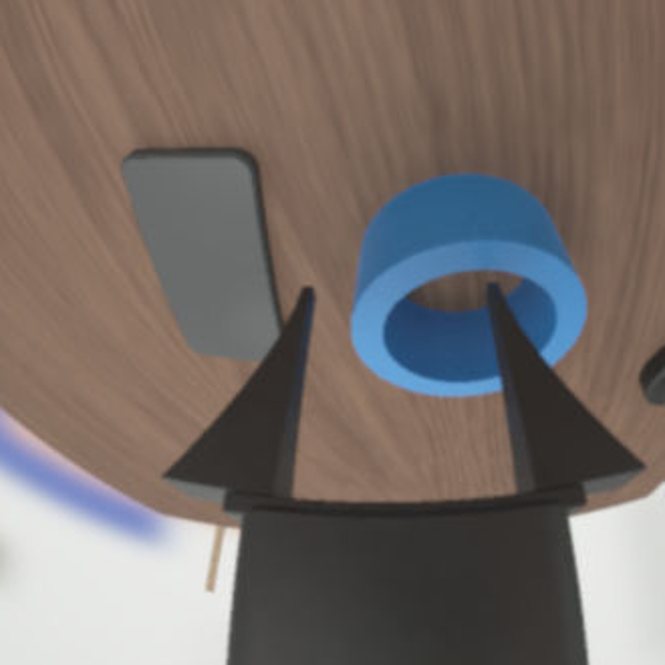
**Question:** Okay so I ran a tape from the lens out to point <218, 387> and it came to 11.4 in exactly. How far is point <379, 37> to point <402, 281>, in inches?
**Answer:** Around 3.2 in

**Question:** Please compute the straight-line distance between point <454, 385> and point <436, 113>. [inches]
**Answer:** Around 4.5 in

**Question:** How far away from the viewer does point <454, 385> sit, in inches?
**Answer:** Around 6.8 in

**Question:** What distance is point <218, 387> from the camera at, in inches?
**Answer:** 11.4 in

